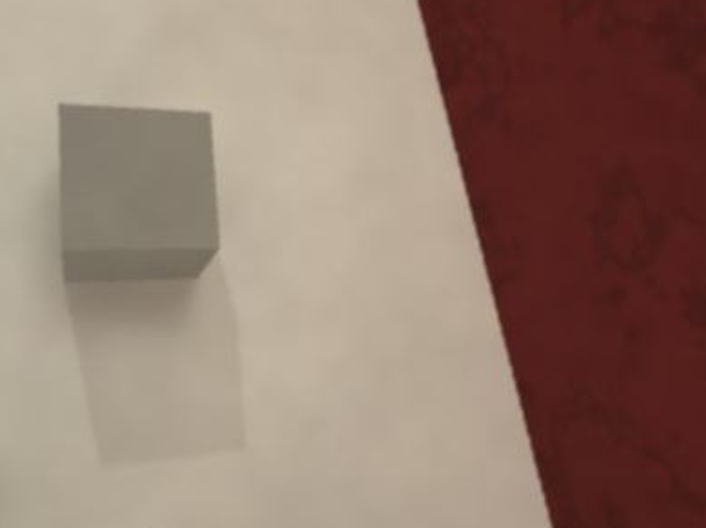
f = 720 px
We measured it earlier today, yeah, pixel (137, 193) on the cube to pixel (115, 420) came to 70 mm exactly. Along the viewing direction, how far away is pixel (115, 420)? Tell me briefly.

216 mm.

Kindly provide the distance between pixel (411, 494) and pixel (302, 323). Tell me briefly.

68 mm

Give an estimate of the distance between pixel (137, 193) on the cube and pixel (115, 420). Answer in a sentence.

That's given as 70 mm.

